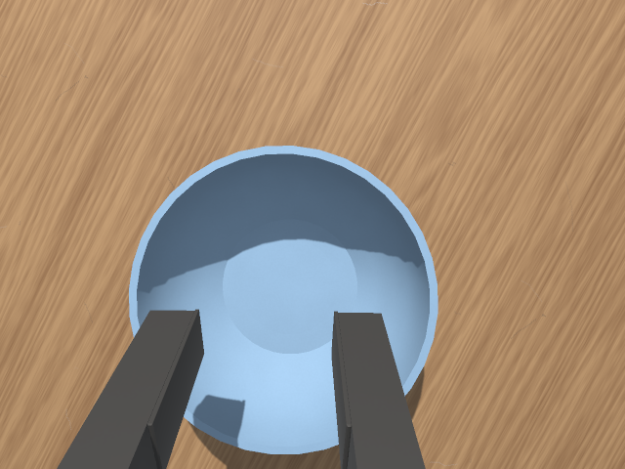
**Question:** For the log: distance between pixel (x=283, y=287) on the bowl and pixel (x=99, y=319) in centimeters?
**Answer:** 9 centimeters.

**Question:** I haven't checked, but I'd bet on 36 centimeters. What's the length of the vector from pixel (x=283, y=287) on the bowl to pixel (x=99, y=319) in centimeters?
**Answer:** 9 centimeters.

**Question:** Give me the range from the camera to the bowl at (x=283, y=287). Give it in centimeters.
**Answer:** 18 centimeters.

